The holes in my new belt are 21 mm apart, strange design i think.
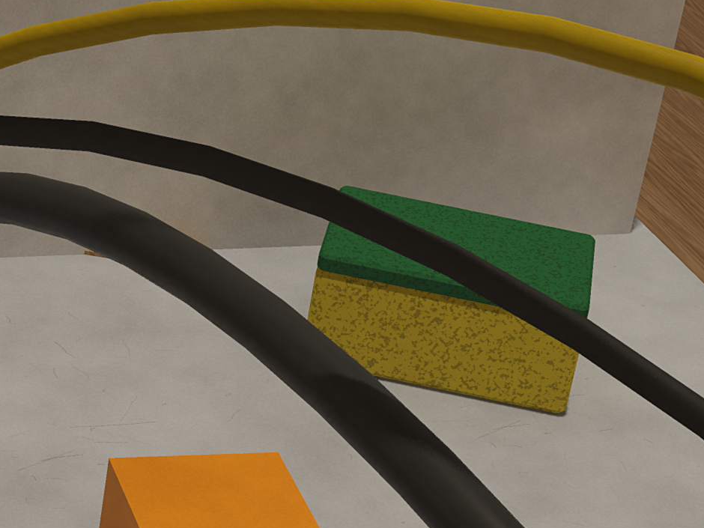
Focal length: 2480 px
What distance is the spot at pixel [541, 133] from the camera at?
It's about 912 mm away.
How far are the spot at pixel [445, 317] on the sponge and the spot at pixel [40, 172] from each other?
It's about 148 mm.
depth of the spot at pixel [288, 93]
863 mm from the camera.
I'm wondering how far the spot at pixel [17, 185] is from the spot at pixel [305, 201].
Estimated: 133 mm.
